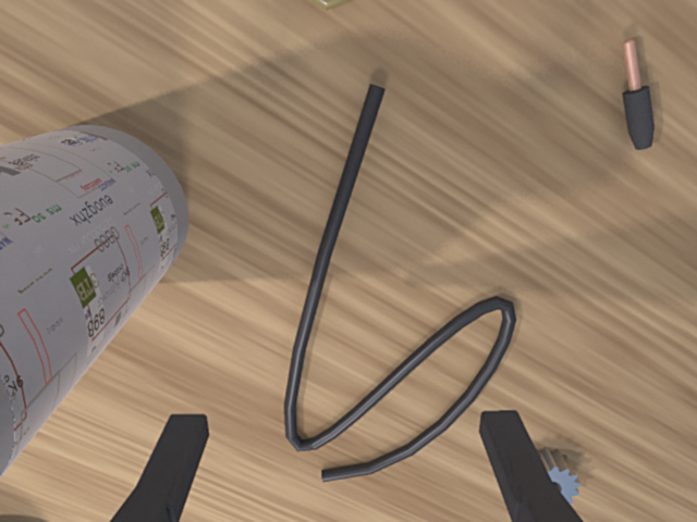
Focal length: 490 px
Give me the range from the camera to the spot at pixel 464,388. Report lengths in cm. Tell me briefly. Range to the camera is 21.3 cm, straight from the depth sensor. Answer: Depth: 21.3 cm.
